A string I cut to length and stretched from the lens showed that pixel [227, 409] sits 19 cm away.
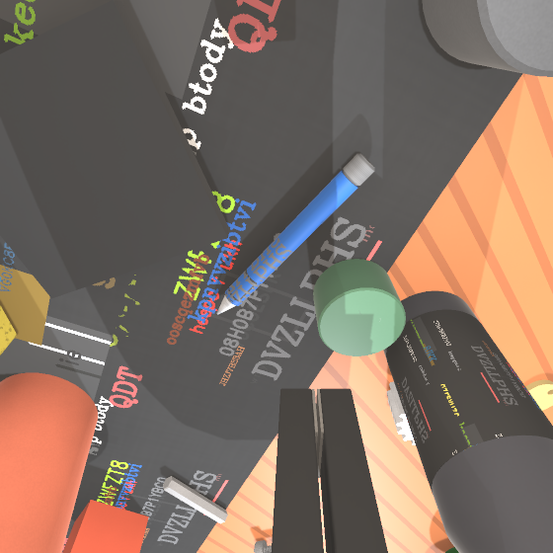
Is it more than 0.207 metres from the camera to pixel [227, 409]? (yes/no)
No.

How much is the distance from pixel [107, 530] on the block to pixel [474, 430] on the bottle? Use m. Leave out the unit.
0.21

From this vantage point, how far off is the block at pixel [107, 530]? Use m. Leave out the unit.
0.222

